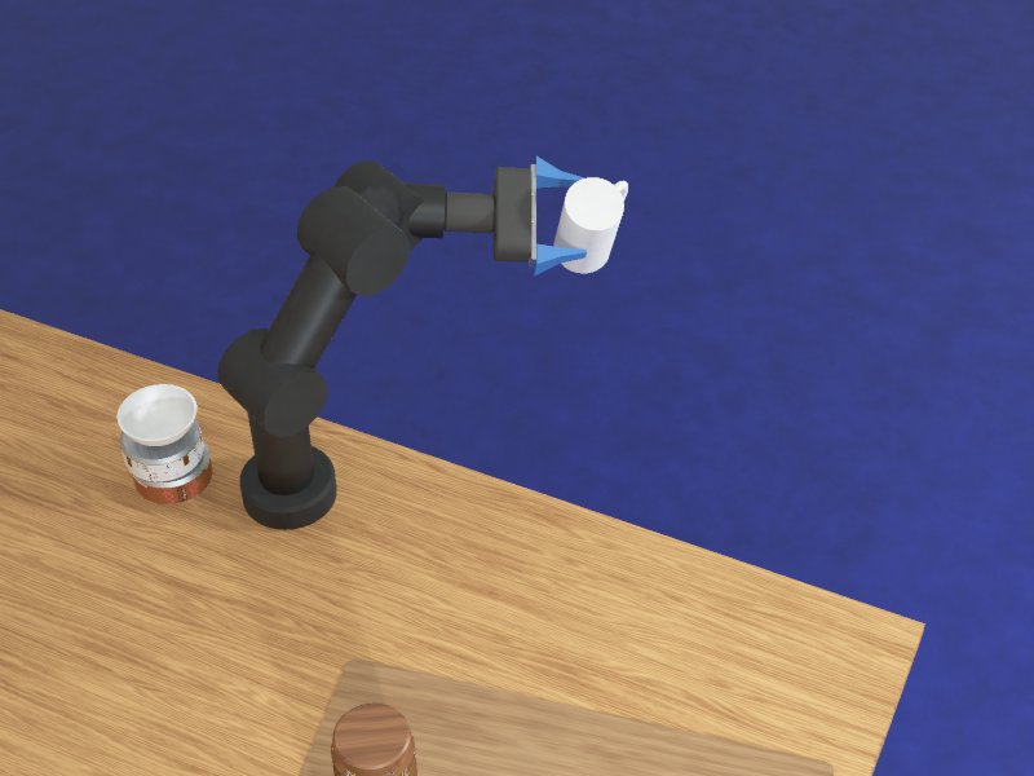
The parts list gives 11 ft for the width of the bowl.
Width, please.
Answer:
Roughly 0.3 ft. The 11 ft figure must have the wrong number or unit.
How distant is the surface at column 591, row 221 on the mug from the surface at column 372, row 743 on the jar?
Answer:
2.2 ft
